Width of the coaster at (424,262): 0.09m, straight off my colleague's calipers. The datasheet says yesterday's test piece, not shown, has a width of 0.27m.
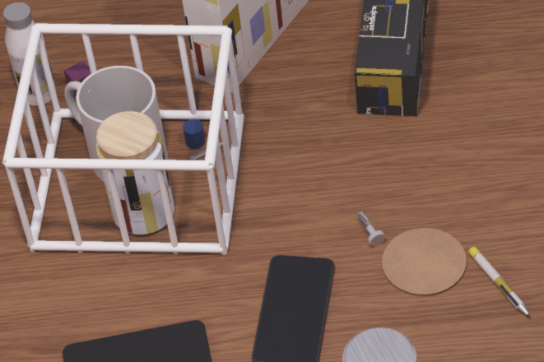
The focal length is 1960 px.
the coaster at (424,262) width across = 0.09m.
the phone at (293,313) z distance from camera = 2.06m.
